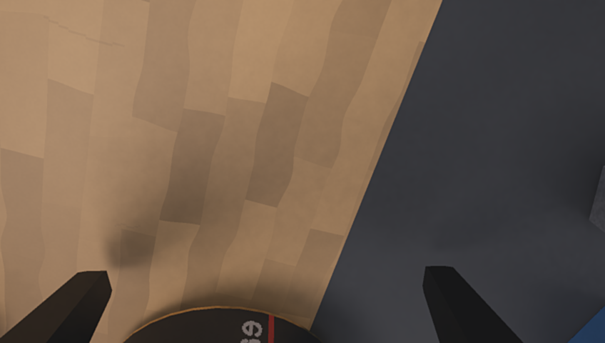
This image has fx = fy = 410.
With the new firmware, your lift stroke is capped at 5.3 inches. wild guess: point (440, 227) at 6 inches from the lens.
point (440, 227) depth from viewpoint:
5 inches
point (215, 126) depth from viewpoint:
4 inches
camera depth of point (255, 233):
5 inches
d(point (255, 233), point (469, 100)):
3 inches
